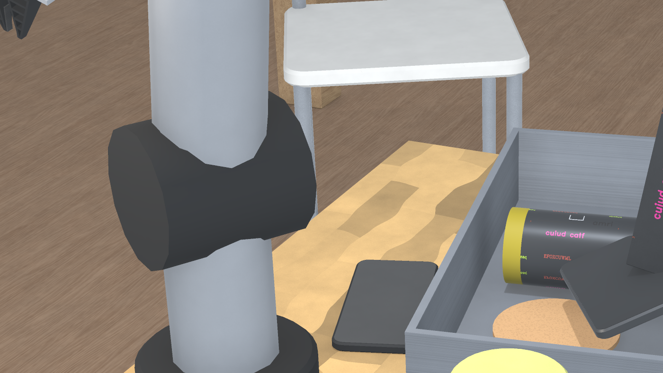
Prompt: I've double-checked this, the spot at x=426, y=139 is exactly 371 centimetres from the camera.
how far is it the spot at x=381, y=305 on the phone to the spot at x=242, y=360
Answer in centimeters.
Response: ~20 centimetres

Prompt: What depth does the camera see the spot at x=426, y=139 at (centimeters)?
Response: 371 centimetres

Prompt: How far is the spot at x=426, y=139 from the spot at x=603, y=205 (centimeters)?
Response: ~224 centimetres

